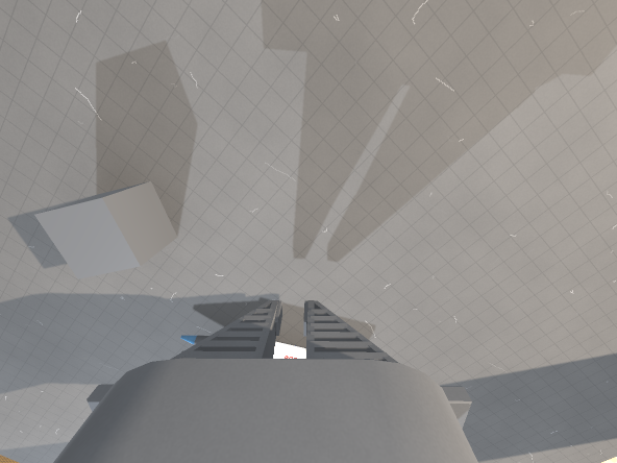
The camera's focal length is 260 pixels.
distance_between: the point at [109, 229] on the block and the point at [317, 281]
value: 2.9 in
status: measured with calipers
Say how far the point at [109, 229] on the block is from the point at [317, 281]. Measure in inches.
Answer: 2.9 in
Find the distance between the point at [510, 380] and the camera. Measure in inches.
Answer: 5 in
